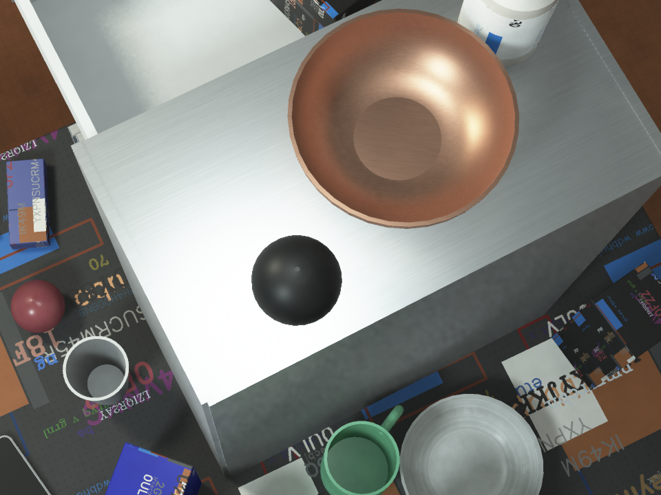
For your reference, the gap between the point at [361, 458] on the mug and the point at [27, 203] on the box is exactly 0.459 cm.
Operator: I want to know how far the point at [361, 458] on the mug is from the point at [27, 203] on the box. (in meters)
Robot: About 0.459 m, going by the photo. Is 0.459 cm a typo?
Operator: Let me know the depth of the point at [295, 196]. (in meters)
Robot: about 0.997 m
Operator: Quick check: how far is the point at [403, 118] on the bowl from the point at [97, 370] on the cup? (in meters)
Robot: about 0.592 m
